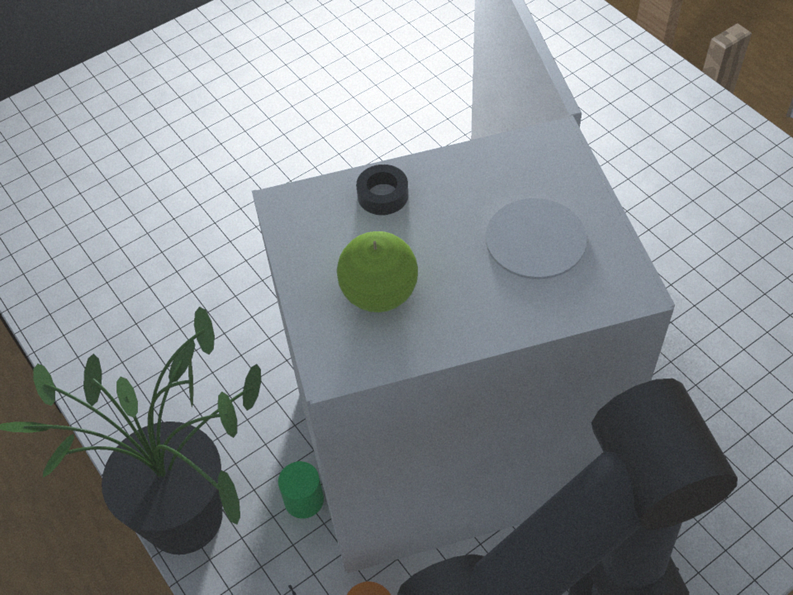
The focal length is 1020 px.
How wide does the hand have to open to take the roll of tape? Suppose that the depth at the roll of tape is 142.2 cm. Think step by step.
Depth ≈ 142.2 cm (from the question)
Edges: (357, 189), (407, 189)
Apparent span = 407 - 357 = 50 px
Real span = depth × apparent span / focal length = 142.2 × 50 / 1020 = 7.0 cm
